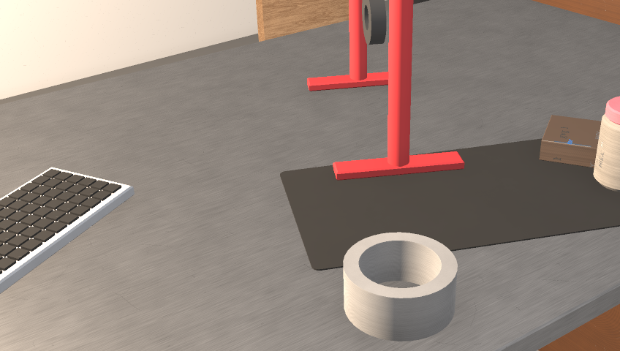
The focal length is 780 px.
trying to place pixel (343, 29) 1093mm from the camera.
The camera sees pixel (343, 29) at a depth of 1477mm.
